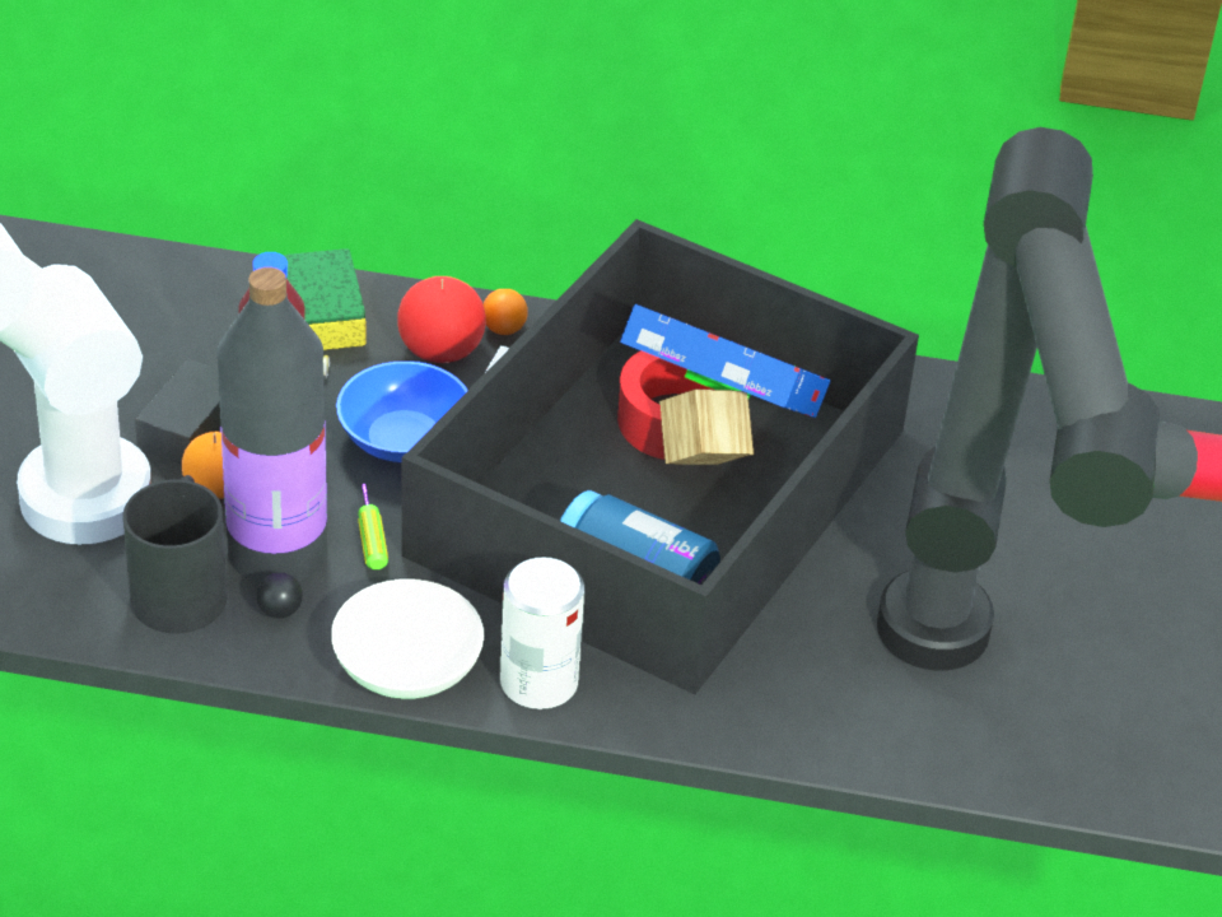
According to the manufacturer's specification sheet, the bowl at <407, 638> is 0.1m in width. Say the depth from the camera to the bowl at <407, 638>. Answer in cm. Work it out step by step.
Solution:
True span ≈ 10.0 cm (as stated)
Opposite edges: (332, 638), (483, 638)
Span in the image = 483 - 332 = 151 px
Focal length ≈ 2840 px
Distance from the camera = focal length · true span / span in the image = 2840 · 10.0 / 151 = 188.1 cm
